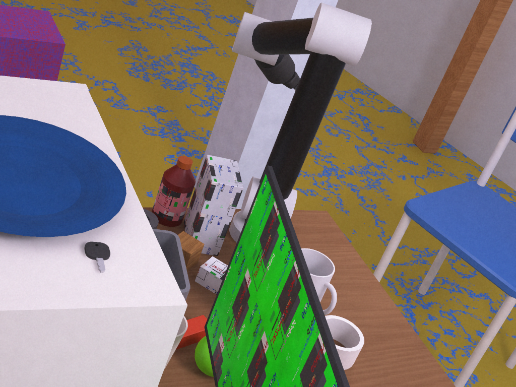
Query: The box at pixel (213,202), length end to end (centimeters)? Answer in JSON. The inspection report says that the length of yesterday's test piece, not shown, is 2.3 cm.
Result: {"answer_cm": 17.1}
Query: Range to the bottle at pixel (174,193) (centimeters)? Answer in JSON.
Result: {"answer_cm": 172.8}
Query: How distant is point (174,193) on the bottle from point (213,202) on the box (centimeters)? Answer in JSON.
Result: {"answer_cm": 10.5}
